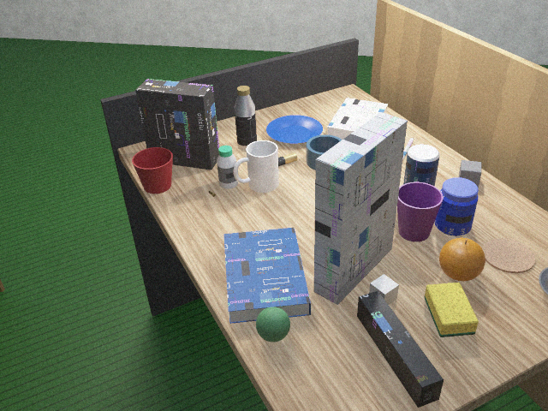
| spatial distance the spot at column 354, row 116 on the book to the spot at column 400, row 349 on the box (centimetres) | 77.9 |
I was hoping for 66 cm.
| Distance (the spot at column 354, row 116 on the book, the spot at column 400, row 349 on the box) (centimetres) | 77.9 |
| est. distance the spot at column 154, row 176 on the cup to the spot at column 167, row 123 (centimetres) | 14.3 |
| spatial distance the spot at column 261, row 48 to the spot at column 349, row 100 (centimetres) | 213.6 |
